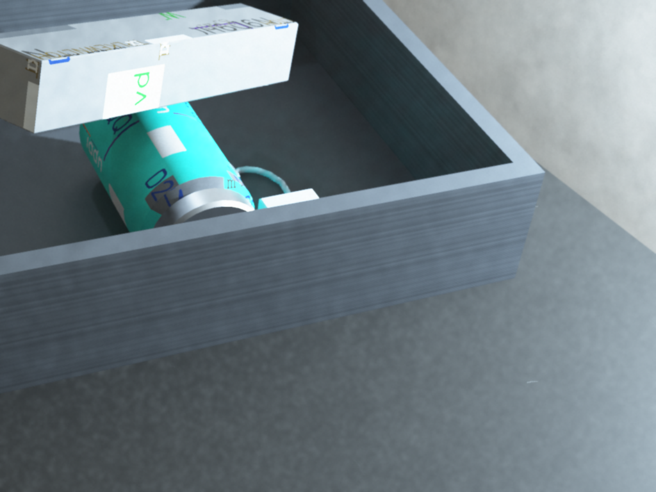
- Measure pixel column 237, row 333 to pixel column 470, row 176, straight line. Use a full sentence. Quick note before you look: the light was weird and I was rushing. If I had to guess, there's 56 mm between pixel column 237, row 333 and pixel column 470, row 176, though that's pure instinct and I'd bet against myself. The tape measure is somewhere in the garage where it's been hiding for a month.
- A straight line from pixel column 237, row 333 to pixel column 470, row 176 would be 148 mm long.
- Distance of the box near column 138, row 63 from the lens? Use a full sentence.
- Measured from the camera, the box near column 138, row 63 is 688 mm away.
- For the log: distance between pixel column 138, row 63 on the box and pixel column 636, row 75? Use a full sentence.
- Going straight from pixel column 138, row 63 on the box to pixel column 636, row 75 covers 657 mm.
